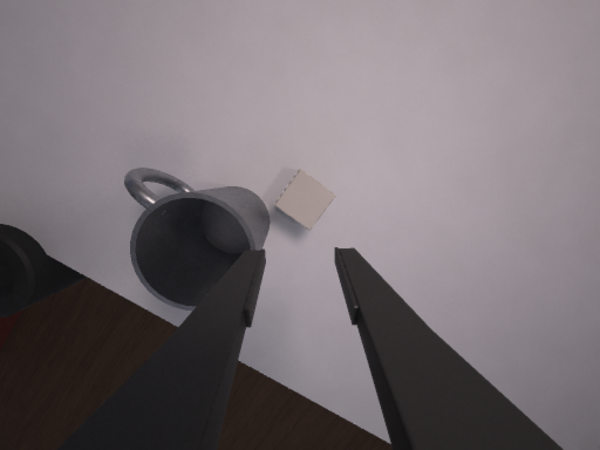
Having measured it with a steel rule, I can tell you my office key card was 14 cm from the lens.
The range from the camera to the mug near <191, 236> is 21.7 cm.
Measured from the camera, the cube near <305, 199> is 21 cm away.
